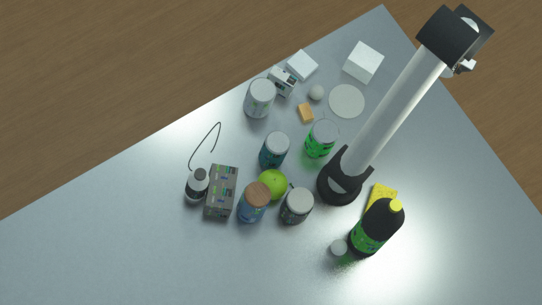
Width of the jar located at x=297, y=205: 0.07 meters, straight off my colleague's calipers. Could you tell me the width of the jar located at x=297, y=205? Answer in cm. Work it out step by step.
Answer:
Actual size ≈ 7.0 cm (your figure)
There's nothing to calculate: the width is 7.0 cm.
